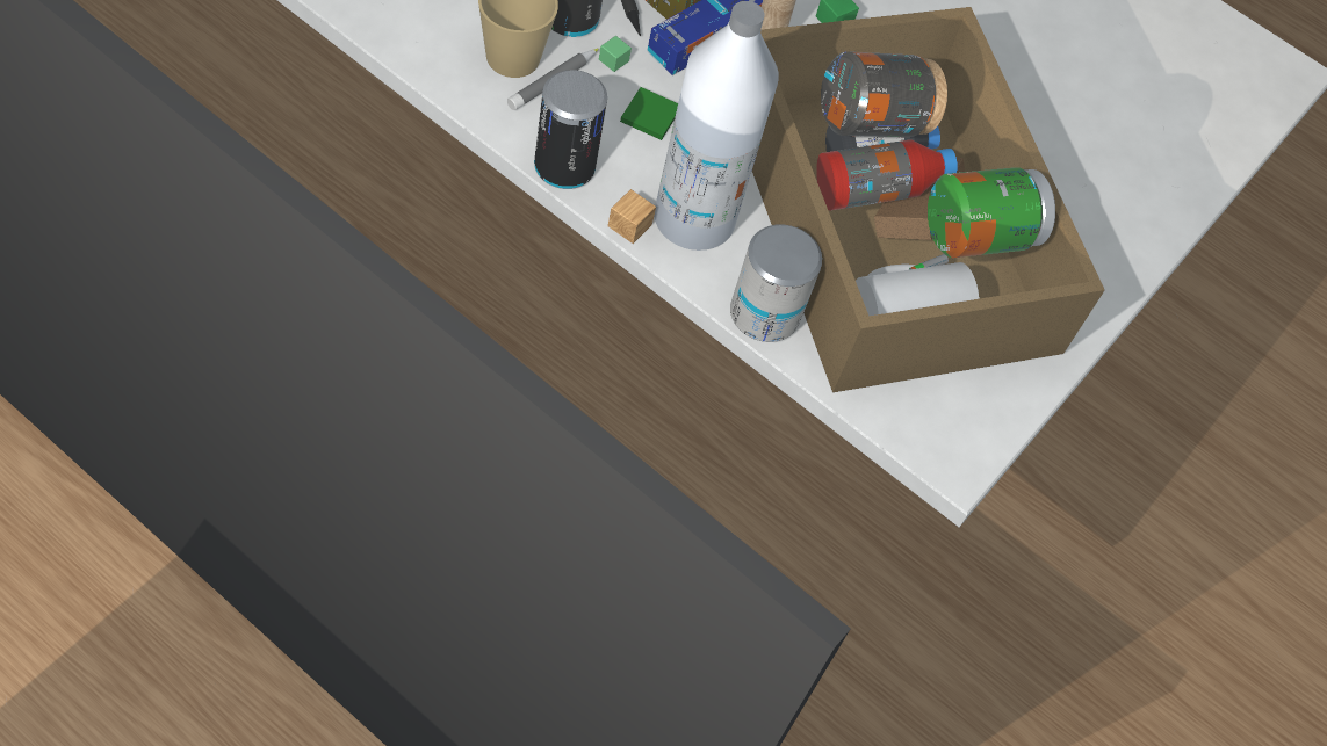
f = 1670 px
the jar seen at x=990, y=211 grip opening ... 0.08 m
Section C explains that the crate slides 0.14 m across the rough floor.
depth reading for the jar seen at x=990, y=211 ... 1.65 m
